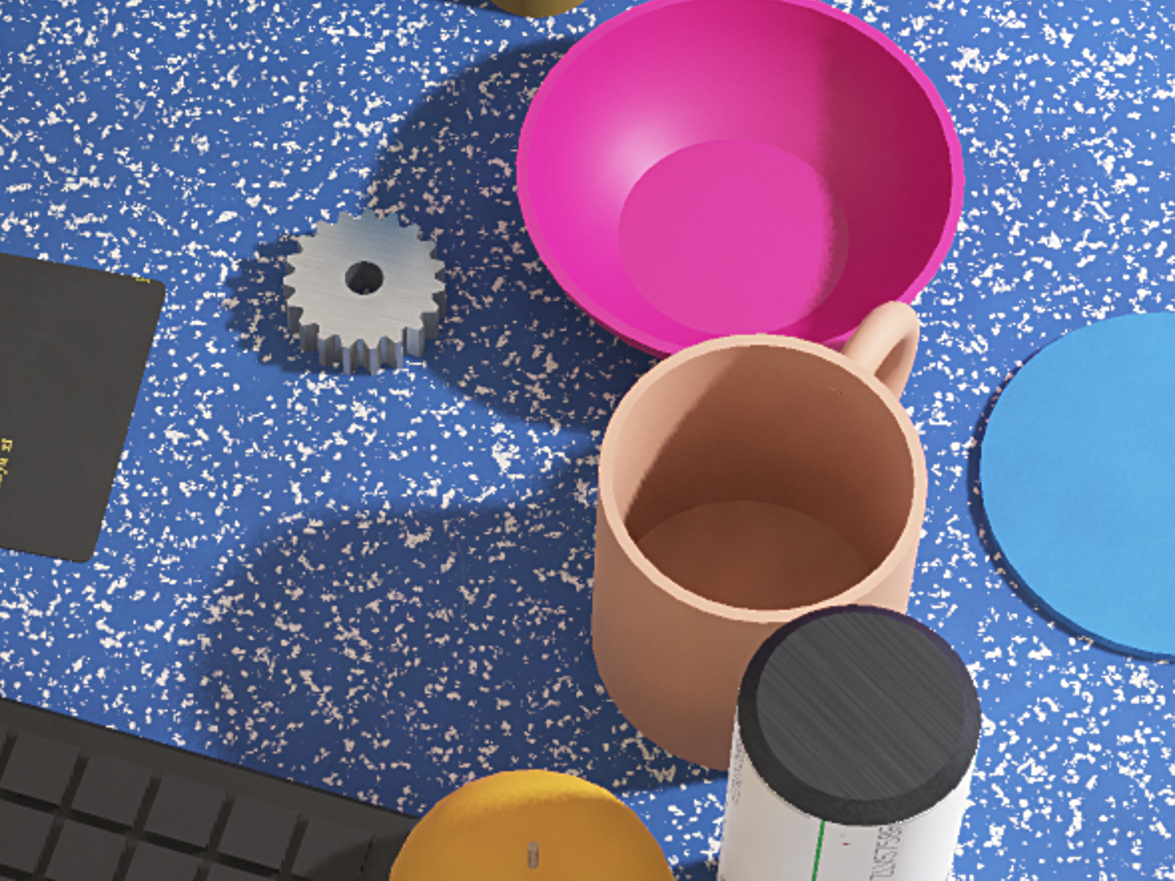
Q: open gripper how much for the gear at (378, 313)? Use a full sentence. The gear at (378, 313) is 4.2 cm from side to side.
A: The true width of the gear at (378, 313) is 4.2 cm.
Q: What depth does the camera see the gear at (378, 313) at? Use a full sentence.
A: The camera sees the gear at (378, 313) at a depth of 116.6 cm.
